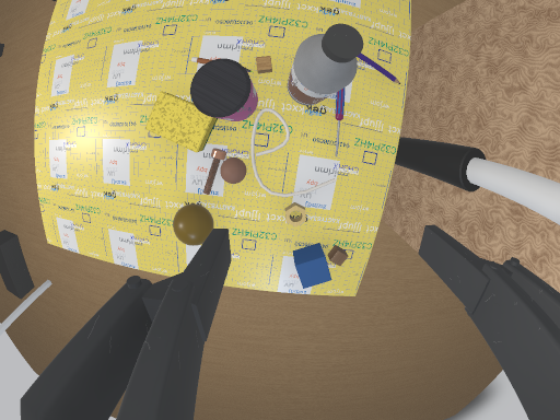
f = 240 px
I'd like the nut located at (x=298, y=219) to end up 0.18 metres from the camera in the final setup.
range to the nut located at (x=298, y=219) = 0.389 metres
